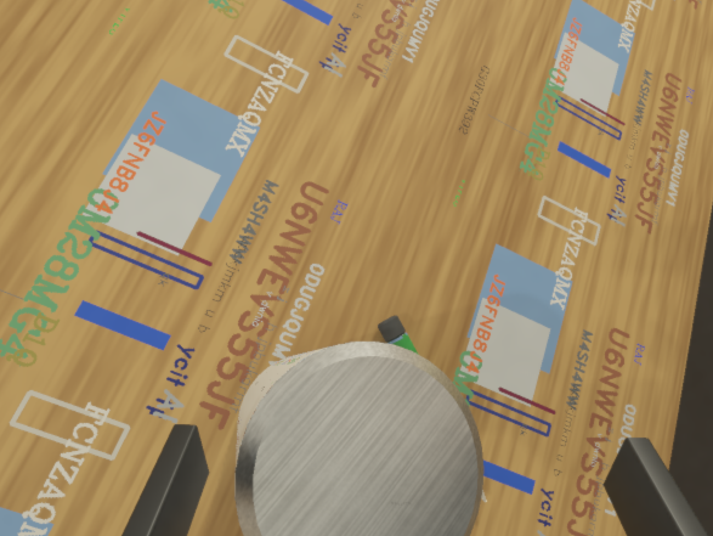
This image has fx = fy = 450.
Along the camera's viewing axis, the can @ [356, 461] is 112 mm out.
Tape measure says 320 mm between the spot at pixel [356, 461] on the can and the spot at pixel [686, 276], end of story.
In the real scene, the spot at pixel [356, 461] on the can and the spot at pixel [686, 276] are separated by 320 mm, point to point.
